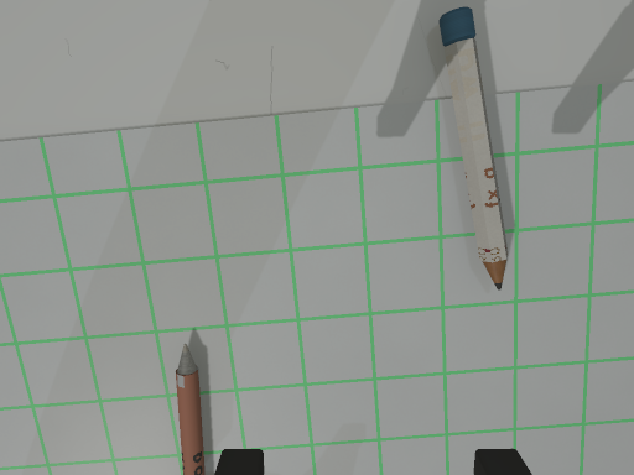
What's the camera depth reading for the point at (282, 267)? about 159 millimetres
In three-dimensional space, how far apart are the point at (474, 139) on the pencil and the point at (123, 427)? about 176 millimetres
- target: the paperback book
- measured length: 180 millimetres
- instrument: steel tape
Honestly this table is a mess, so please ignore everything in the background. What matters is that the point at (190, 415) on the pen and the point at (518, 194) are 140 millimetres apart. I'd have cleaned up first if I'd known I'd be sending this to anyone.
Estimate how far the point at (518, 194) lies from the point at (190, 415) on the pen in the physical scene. 140 millimetres
